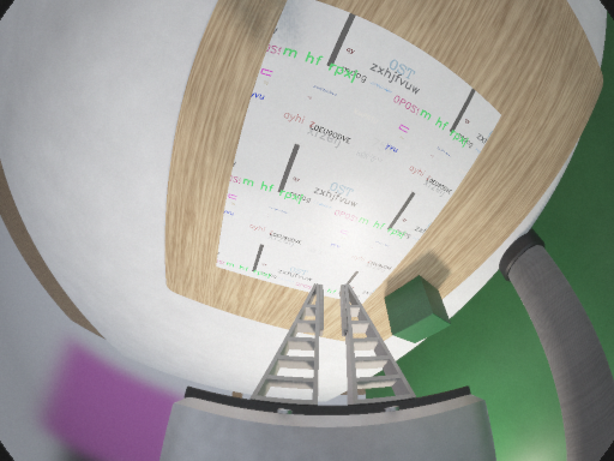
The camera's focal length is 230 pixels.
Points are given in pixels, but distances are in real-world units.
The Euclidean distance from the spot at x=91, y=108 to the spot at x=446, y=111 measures 35.2 cm.
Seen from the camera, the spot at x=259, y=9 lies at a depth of 11.2 cm.
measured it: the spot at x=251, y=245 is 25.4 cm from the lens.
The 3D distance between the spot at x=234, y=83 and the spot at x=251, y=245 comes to 16.8 cm.
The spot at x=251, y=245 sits 25.4 cm from the camera.
